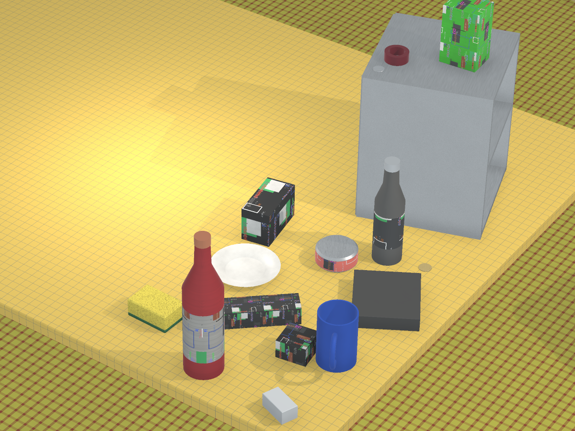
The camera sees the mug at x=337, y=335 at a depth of 3.53 m.
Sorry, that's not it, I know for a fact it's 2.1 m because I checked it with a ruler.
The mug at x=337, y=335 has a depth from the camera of 2.1 m.
